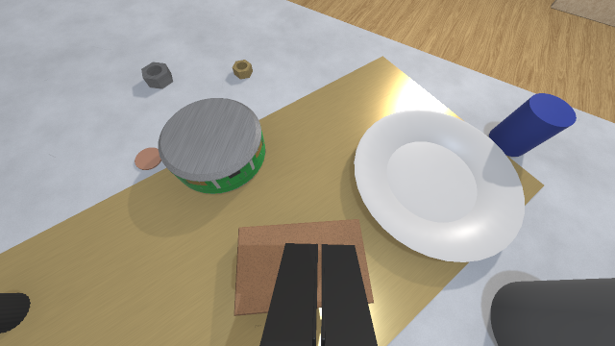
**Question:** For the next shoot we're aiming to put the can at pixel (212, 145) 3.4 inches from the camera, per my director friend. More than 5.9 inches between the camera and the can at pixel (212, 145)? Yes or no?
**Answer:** Yes.

